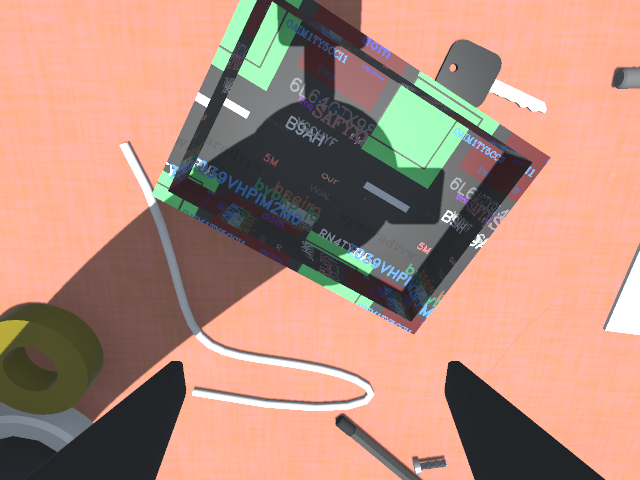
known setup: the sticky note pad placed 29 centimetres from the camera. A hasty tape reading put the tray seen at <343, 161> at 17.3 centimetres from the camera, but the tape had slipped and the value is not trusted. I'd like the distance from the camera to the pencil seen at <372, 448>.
28 centimetres.
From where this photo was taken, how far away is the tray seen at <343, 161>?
21.8 centimetres.
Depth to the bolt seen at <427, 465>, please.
28.7 centimetres.
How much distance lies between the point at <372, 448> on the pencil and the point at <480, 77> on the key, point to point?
23.8 centimetres.
